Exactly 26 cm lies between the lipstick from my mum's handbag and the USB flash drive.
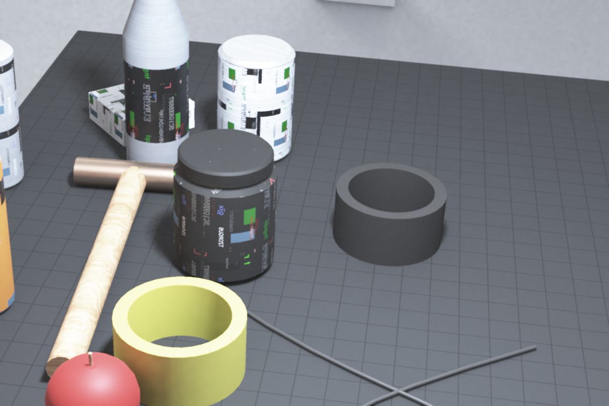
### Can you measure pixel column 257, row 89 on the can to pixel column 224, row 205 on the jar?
20.5 cm

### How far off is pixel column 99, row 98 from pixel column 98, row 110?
1.2 cm

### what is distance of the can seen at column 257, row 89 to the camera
107.3 cm

